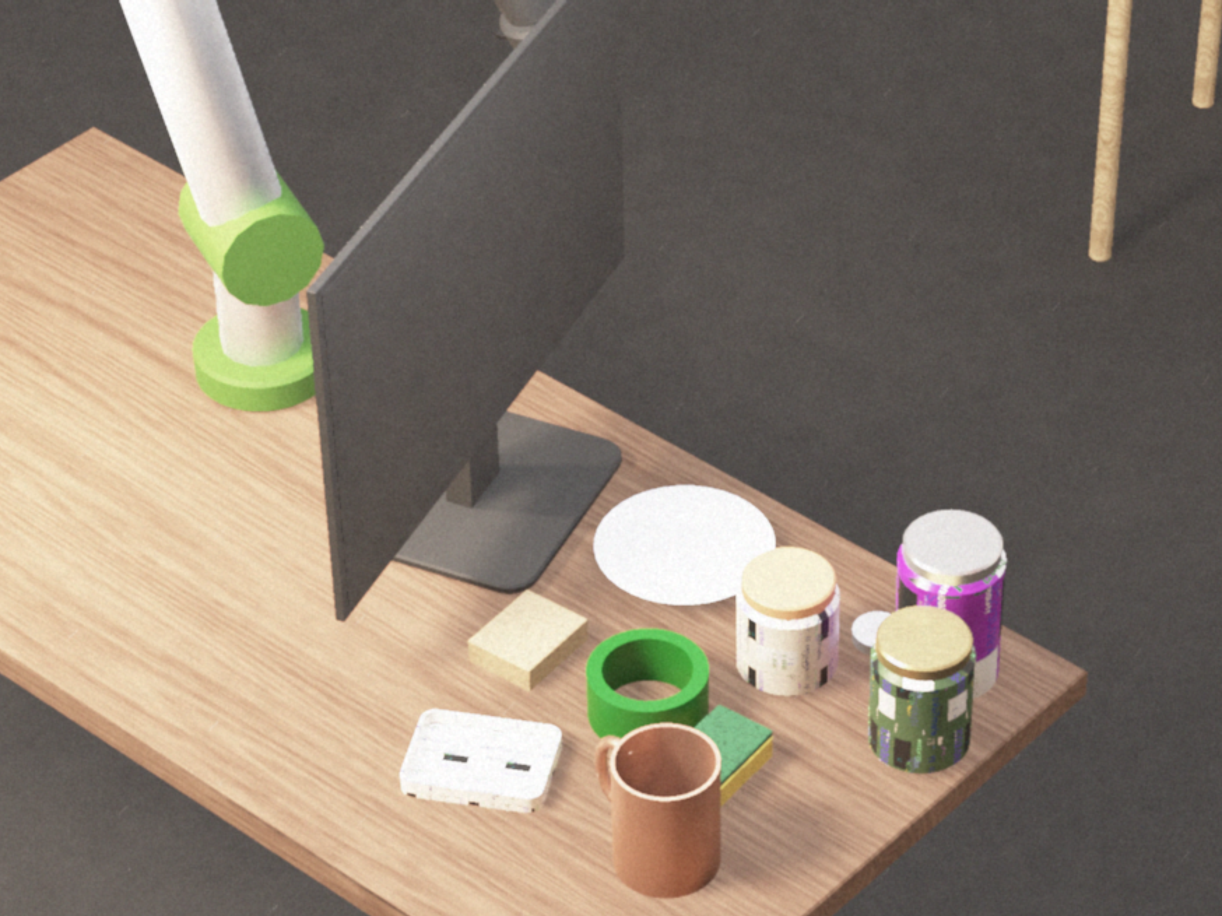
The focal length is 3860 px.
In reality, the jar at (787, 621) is 0.08m wide.
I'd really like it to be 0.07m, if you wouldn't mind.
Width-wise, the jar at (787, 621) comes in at 0.08m.
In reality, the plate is 0.16m wide.
